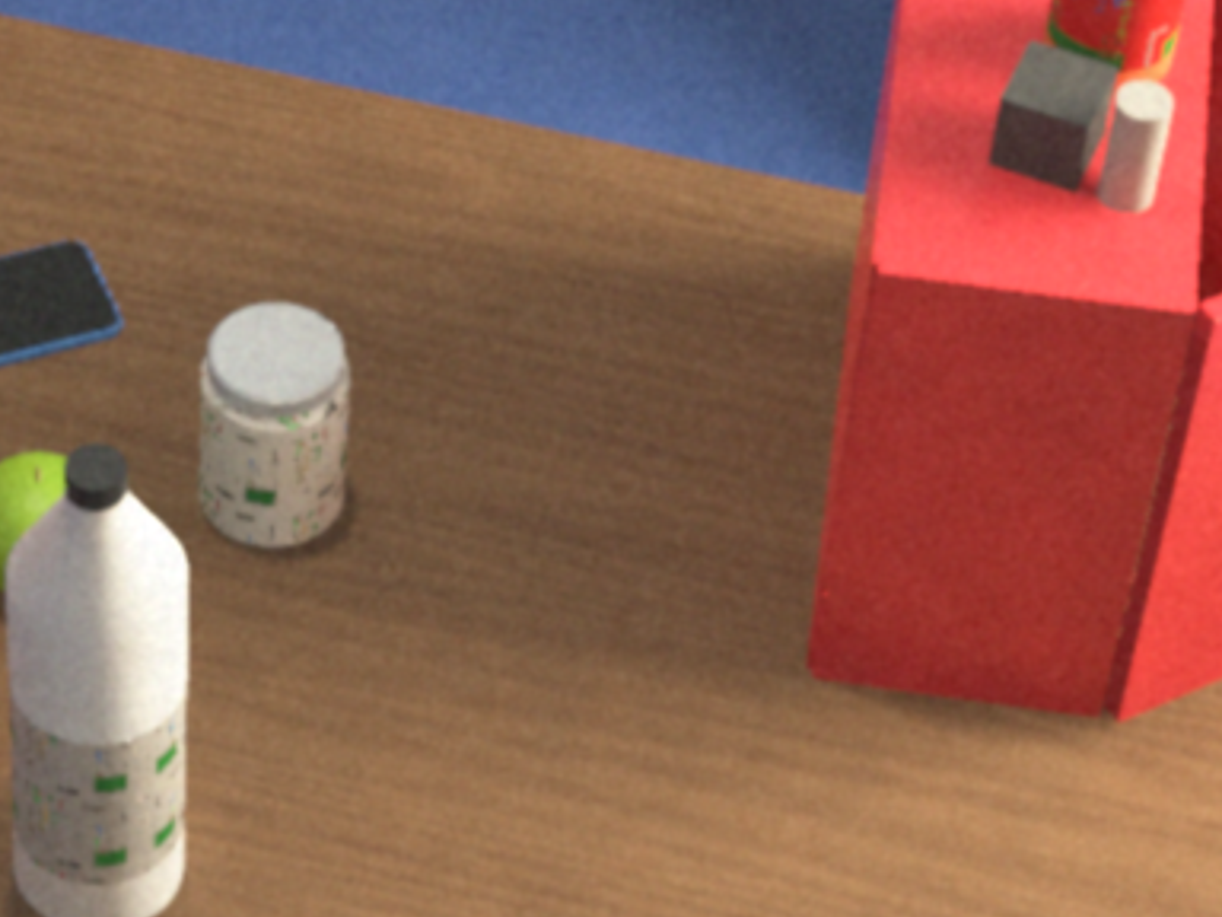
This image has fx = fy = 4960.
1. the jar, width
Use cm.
8 cm
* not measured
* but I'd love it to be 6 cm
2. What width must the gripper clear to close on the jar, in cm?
8 cm
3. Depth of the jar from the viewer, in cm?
265 cm
